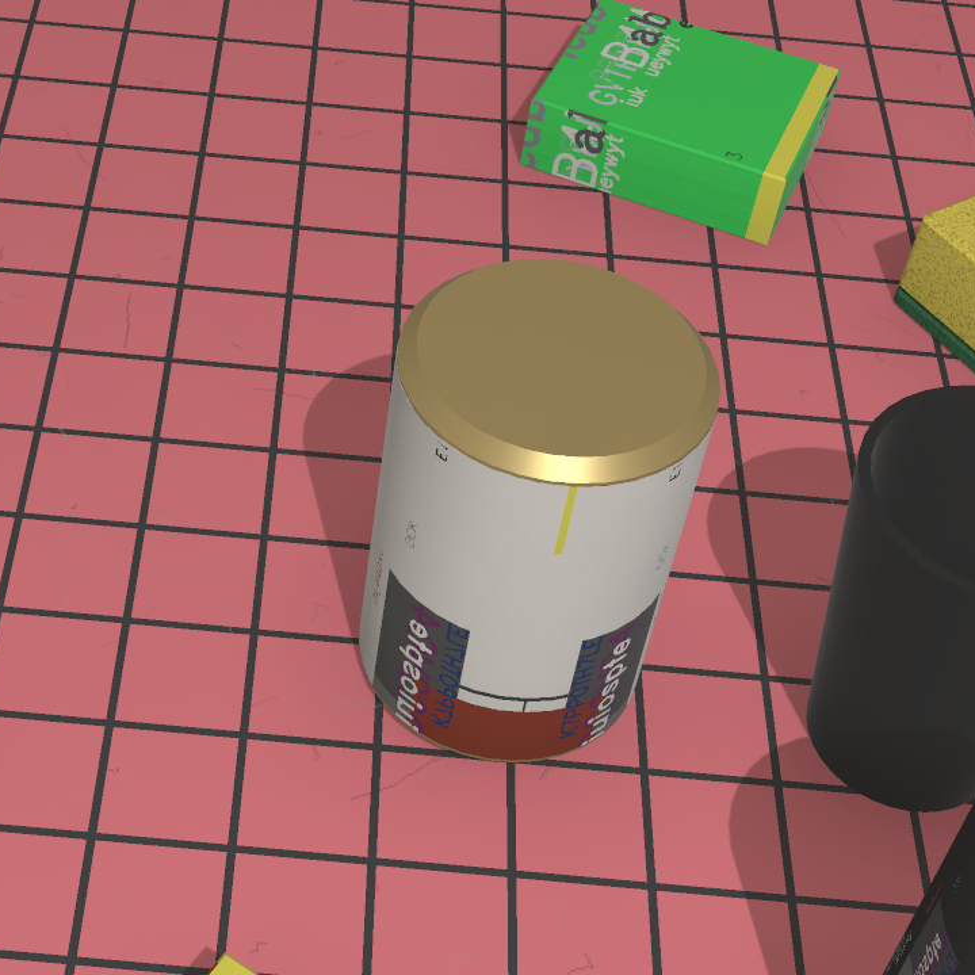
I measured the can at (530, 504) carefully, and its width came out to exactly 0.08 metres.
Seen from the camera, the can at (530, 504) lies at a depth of 0.49 metres.
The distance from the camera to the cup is 0.51 metres.
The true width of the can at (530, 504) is 0.08 metres.
